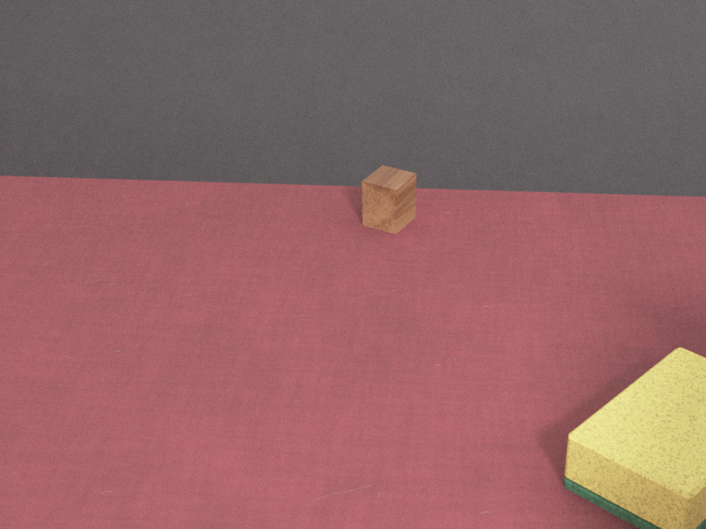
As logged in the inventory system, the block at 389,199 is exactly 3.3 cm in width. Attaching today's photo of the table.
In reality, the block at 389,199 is 3.3 cm wide.
